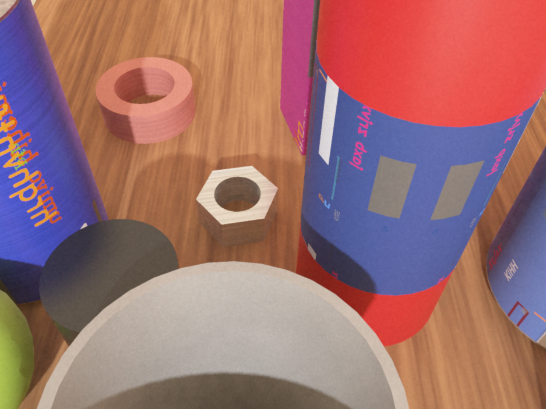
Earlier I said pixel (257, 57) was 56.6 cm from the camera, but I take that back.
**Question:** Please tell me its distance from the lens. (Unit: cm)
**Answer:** It's about 33.3 cm away.

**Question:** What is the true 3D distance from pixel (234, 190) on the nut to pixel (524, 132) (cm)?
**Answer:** 16.5 cm or so.

